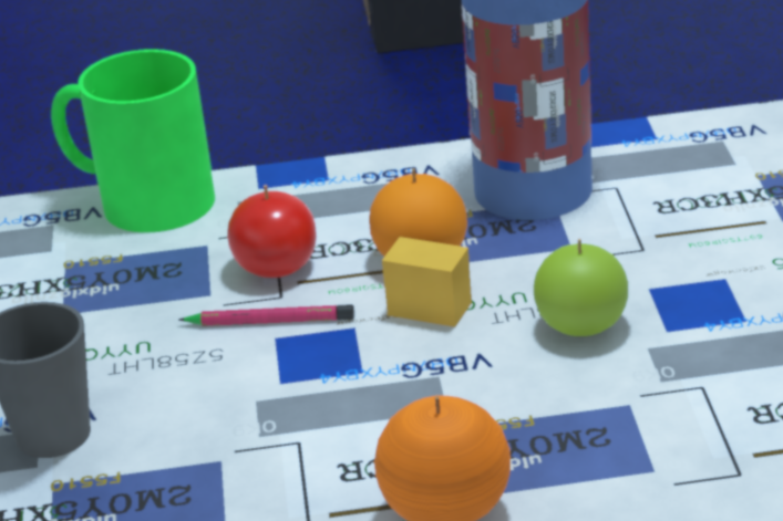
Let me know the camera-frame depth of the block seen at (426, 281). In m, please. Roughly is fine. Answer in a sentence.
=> The camera sees the block seen at (426, 281) at a depth of 1.2m.
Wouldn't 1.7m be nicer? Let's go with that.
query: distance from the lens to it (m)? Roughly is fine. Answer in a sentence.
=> Measured from the camera, the block seen at (426, 281) is 1.2m away.
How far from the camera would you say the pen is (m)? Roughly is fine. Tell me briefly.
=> The distance from the camera to the pen is 1.3m.
